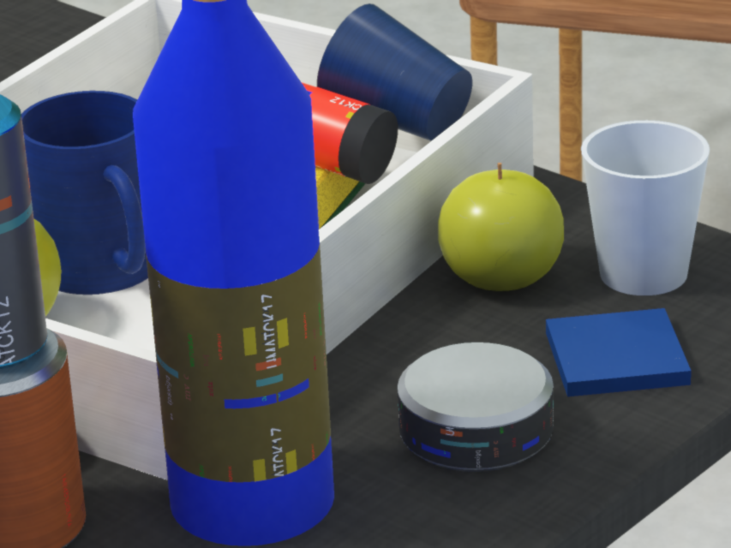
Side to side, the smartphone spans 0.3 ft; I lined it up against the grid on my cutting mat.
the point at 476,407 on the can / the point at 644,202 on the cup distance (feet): 0.6
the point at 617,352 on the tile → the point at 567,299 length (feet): 0.3
